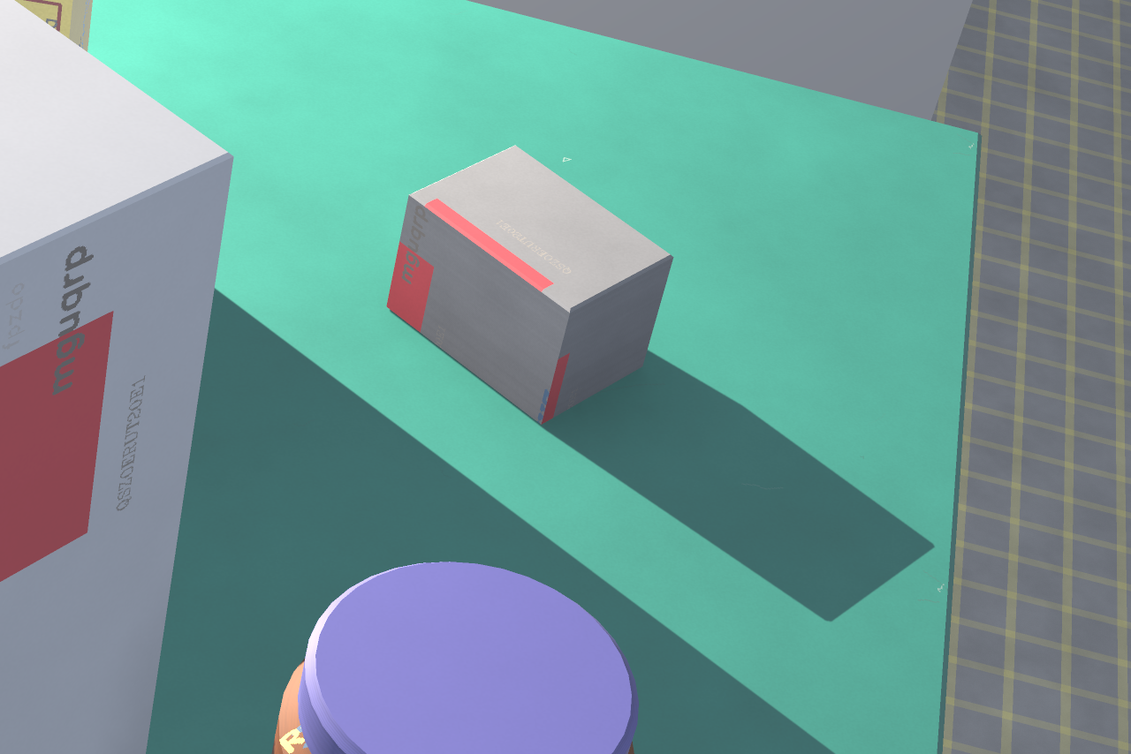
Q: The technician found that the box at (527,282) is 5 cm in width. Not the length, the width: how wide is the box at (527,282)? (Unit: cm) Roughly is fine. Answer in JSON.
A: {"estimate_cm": 5}
